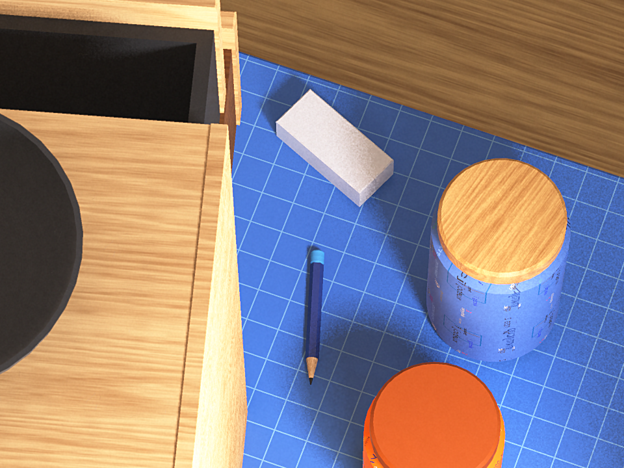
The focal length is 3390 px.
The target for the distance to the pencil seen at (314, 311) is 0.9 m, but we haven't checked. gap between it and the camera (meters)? Approx. 2 m
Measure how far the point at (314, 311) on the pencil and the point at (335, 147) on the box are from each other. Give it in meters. Approx. 0.1 m
